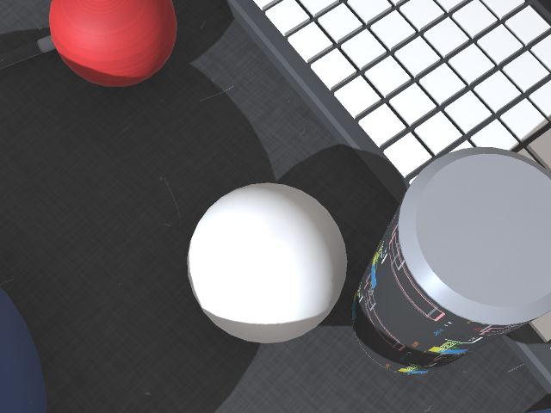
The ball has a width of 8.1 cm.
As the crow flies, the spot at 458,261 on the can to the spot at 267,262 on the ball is 11.2 cm.
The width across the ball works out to 8.1 cm.
